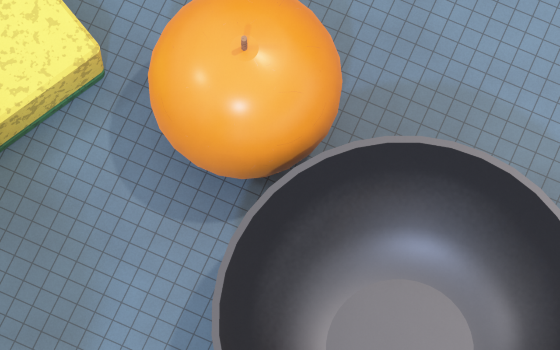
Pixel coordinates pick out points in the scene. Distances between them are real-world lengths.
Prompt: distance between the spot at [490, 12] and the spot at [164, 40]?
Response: 15.8 centimetres.

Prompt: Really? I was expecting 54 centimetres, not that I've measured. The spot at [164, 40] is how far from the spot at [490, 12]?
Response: 15.8 centimetres.

